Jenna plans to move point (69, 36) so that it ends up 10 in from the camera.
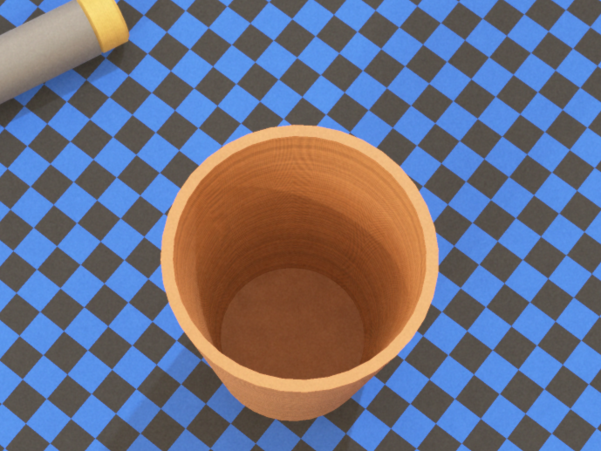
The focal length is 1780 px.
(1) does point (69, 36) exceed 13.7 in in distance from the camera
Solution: Yes
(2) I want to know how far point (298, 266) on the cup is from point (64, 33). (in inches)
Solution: The 3D distance between point (298, 266) on the cup and point (64, 33) comes to 3.9 in.
